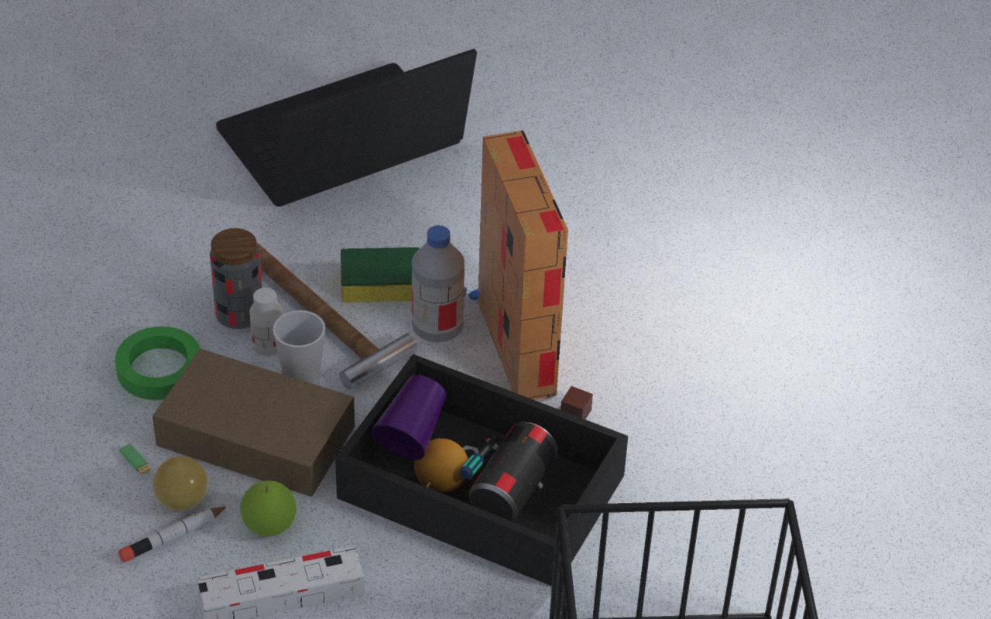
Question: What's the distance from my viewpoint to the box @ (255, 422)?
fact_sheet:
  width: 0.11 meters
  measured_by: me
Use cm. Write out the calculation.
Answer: Real span ~ 11.0 cm (from the question)
Endpoints: (236, 472), (270, 370)
Span in pixels = sqrt((270 - 236)**2 + (472 - 370)**2) = 108 px
Focal length ~ 2090 px
Depth = focal length * real span / span in pixels = 2090 * 11.0 / 108 = 212.9 cm
